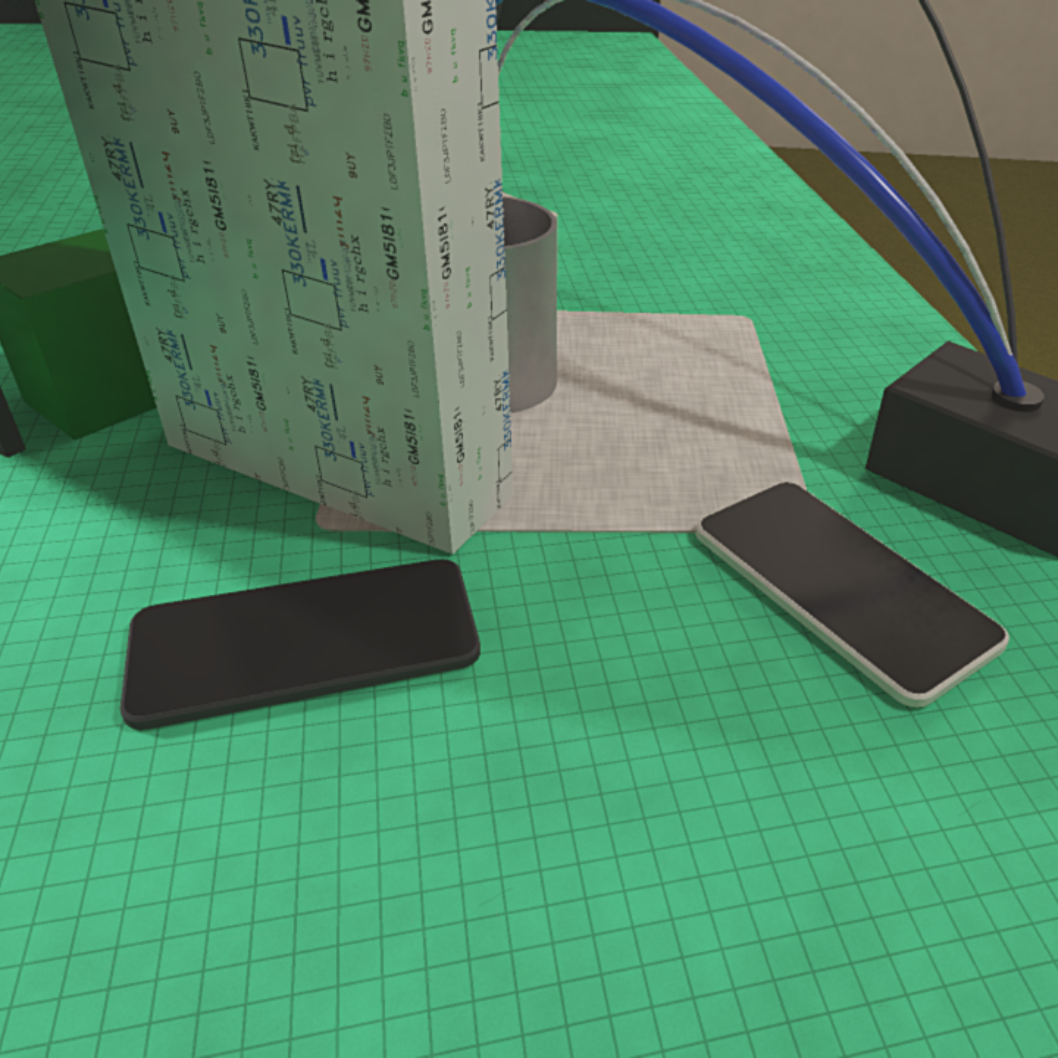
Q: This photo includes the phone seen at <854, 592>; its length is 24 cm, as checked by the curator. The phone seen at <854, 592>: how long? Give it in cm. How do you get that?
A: Actual size = 24.0 cm (your figure)
No estimate is needed, so the answer is 24.0 cm.
